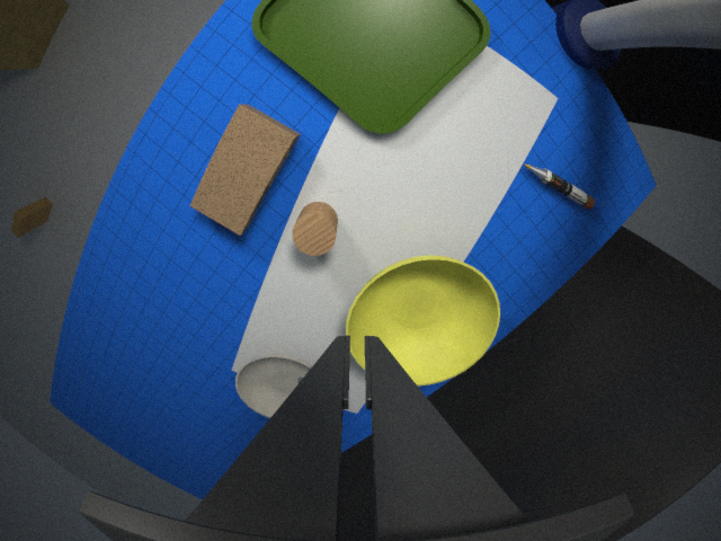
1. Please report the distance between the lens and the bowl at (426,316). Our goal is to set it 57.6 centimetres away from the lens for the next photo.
42.9 centimetres
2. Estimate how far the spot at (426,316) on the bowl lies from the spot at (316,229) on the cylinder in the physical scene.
18.9 centimetres
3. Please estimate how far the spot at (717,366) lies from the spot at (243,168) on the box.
68.1 centimetres
